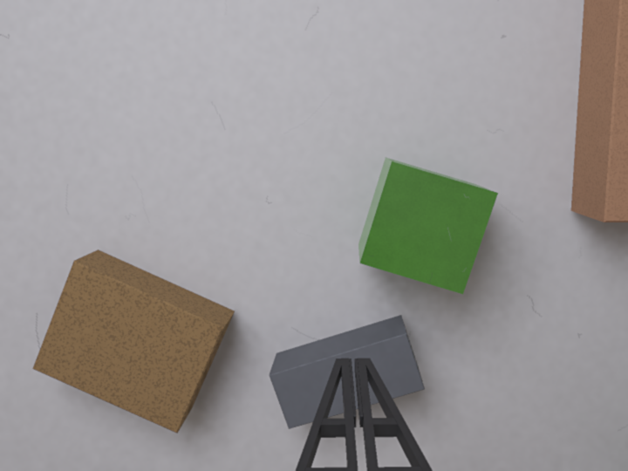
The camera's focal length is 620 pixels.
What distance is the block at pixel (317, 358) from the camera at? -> The camera is 301 mm from the block at pixel (317, 358).
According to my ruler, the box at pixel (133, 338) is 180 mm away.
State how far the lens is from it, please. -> The camera is 180 mm from the box at pixel (133, 338).
